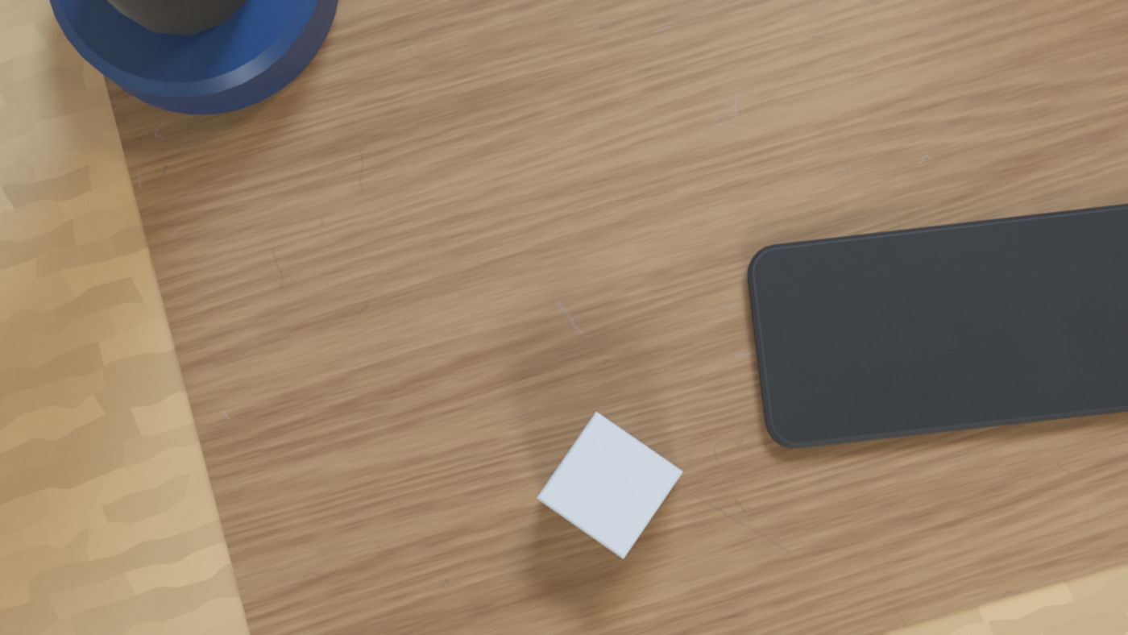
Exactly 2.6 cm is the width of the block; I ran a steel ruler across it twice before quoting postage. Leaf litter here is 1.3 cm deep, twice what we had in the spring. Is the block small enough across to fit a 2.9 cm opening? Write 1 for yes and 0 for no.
1
